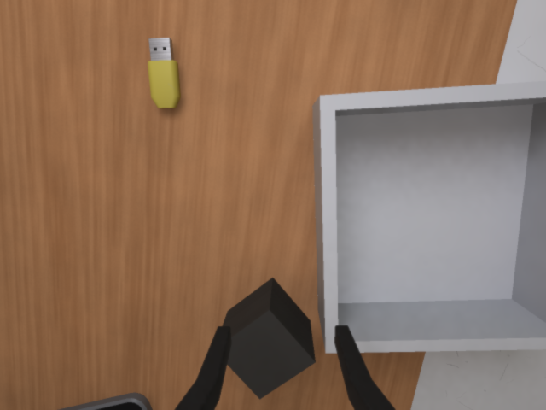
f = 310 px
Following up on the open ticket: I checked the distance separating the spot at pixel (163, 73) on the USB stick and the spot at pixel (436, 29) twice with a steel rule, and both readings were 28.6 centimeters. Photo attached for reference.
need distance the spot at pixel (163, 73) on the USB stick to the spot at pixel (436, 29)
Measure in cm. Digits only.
28.6
